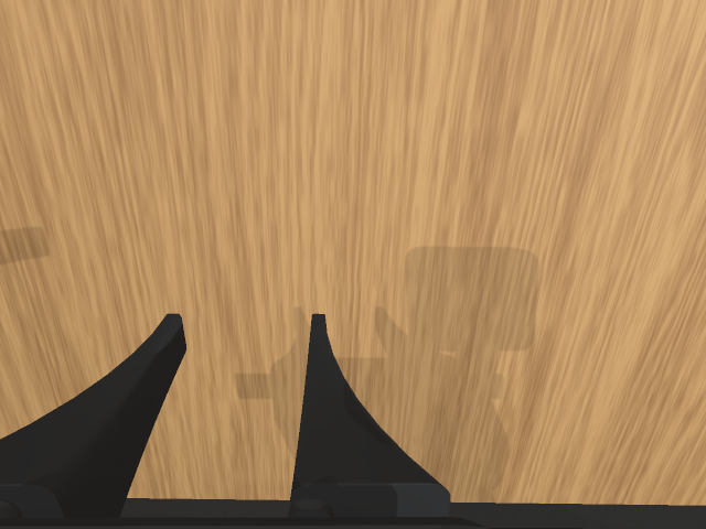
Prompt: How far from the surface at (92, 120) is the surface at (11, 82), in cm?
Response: Around 2.7 cm.

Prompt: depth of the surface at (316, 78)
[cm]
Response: Around 16.4 cm.

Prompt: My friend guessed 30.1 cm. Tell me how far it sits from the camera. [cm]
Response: Around 16.4 cm.

